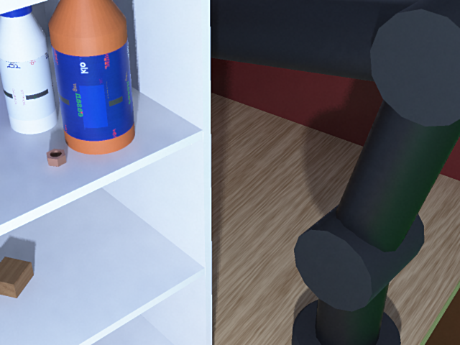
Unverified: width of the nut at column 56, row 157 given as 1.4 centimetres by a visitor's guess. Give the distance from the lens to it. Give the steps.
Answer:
Physical size: about 1.6 cm
Edges: (47, 159), (65, 156)
Size in the image = sqrt((65 - 47)^2 + (159 - 156)^2) = 18 px
Focal length: about 730 px
Distance = focal length * physical size / size in the image = 730 * 1.6 / 18 = 64.9 cm
